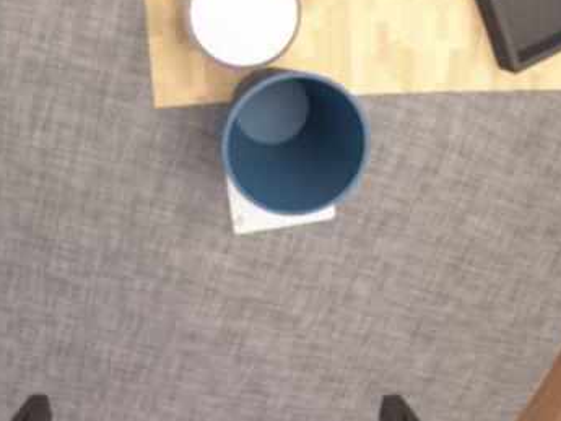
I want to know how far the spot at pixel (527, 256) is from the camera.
The spot at pixel (527, 256) sits about 55.5 centimetres away.
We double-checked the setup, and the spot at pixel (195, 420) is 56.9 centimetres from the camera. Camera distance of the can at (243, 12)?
The camera is 31 centimetres from the can at (243, 12).
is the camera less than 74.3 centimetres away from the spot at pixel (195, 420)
Yes
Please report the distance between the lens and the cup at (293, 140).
That's 45.8 centimetres.
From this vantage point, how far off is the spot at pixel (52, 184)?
It's 45.4 centimetres away.
